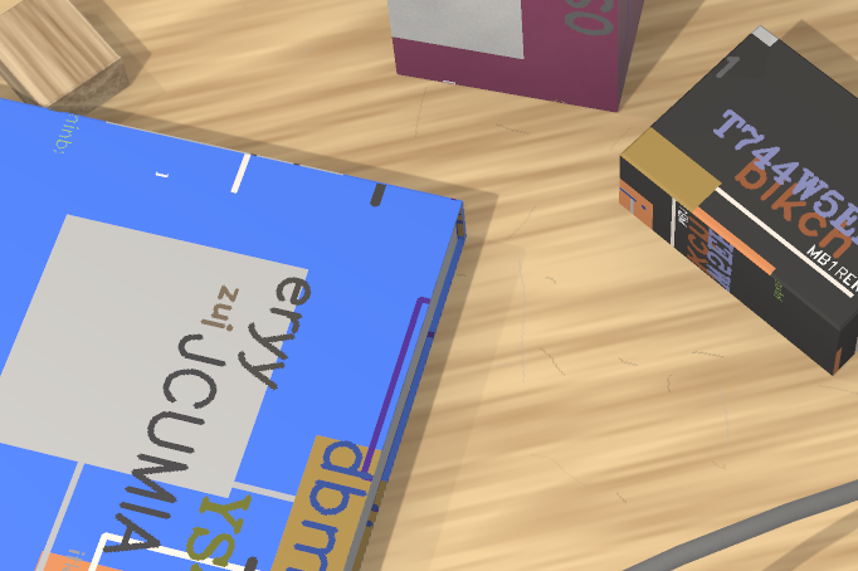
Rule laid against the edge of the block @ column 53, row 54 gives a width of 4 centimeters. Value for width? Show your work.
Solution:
Actual size = 4.0 cm, as given
Answer: 4.0 cm
